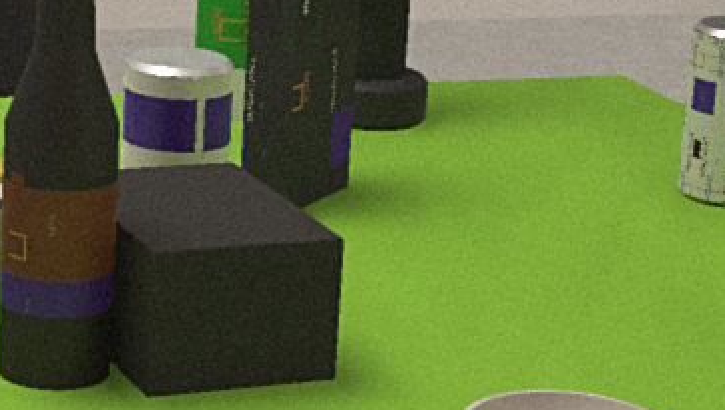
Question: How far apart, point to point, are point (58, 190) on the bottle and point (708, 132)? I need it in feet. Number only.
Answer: 1.9

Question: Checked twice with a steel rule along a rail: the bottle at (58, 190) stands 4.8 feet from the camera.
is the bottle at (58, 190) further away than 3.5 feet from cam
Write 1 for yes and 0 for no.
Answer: 1

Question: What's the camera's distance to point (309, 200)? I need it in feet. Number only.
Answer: 6.2

